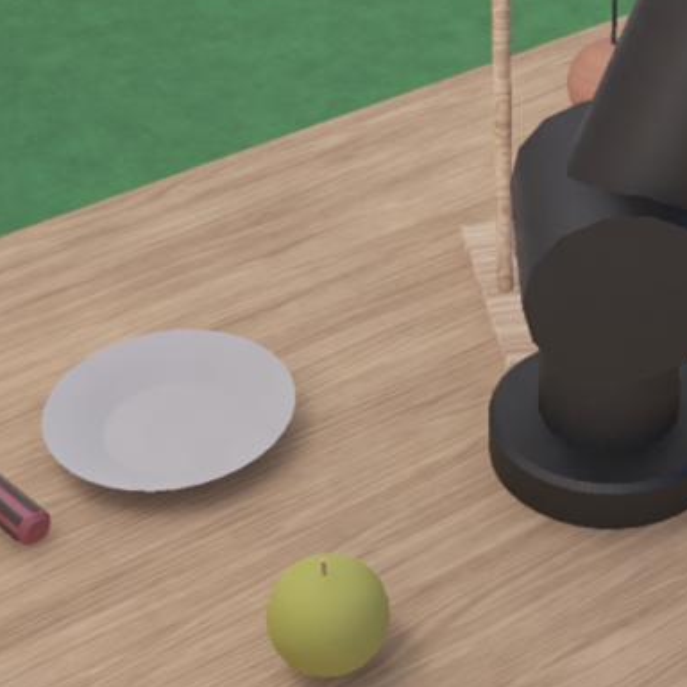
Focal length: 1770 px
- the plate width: 0.147 m.
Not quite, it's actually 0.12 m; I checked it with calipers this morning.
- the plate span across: 0.12 m.
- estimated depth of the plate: 0.881 m.
